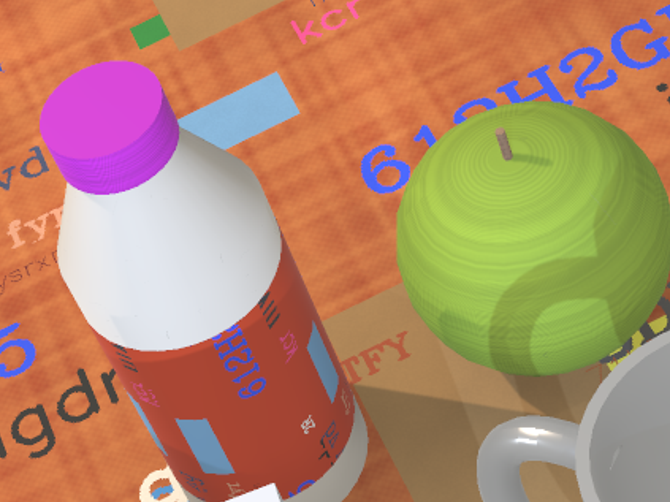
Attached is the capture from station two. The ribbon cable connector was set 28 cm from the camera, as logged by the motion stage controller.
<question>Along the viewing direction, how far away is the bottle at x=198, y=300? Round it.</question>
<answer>58 cm</answer>
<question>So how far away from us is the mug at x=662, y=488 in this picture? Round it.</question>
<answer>56 cm</answer>
